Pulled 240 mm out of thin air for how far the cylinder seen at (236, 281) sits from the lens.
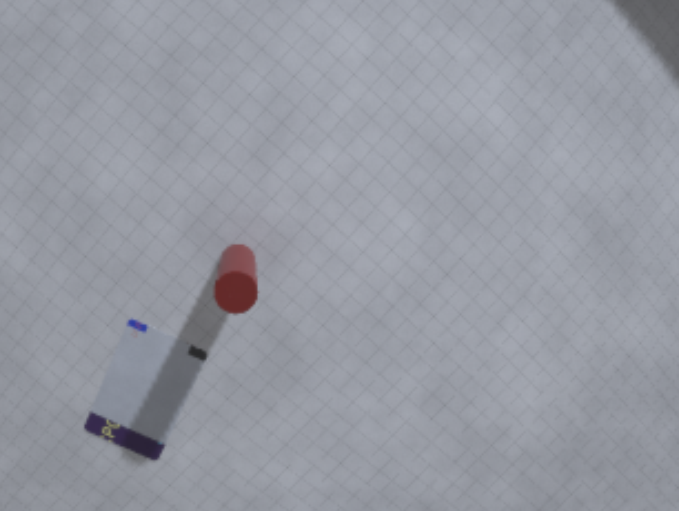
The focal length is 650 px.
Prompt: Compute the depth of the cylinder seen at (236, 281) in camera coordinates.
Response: Along the camera's viewing axis, the cylinder seen at (236, 281) is 309 mm out.

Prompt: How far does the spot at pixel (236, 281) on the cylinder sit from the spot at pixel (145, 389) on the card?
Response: Taking depth into account, the spot at pixel (145, 389) on the card and the spot at pixel (236, 281) on the cylinder are 133 mm apart.

